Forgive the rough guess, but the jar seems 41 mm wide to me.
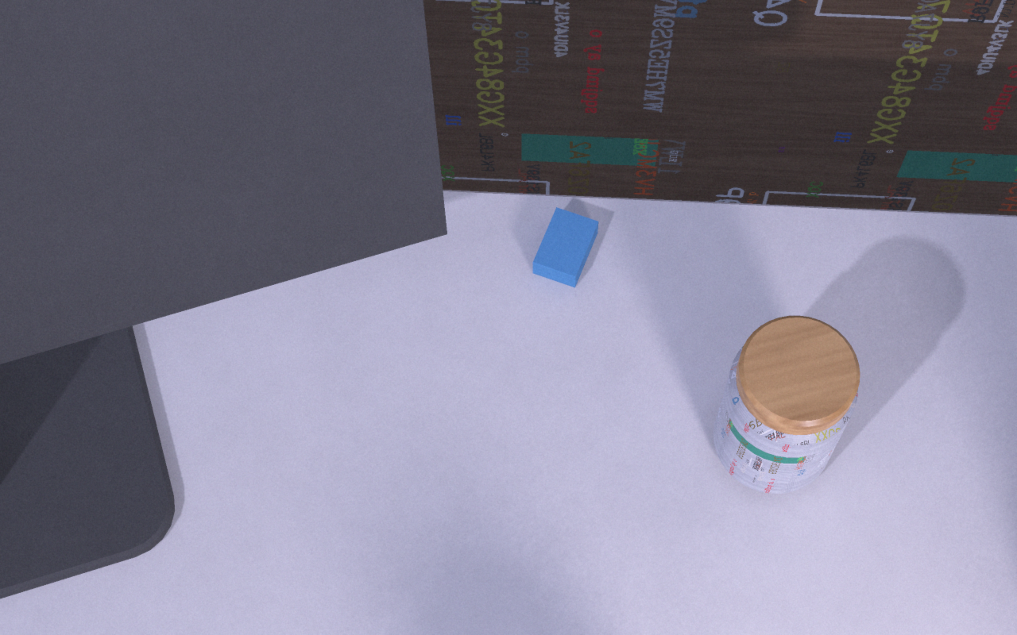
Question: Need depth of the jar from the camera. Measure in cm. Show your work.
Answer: Physical size: about 5.8 cm
Edges: (728, 375), (841, 432)
Apparent size = sqrt((841 - 728)^2 + (432 - 375)^2) = 127 px
Focal length: about 1580 px
Depth = focal length * physical size / apparent size = 1580 * 5.8 / 127 = 72.2 cm
